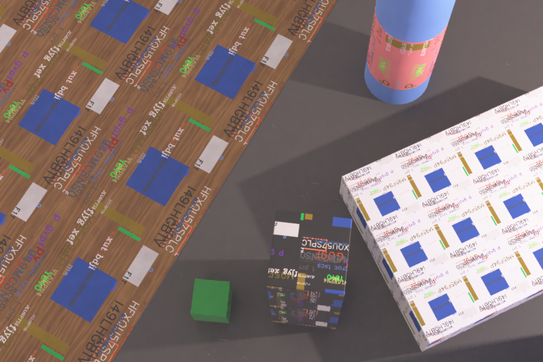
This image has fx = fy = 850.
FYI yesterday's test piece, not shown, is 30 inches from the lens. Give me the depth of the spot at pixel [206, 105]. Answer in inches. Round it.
68 inches
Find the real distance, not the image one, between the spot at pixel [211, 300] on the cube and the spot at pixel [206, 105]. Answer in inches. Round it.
35 inches
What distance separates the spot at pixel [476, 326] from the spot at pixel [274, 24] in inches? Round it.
40 inches
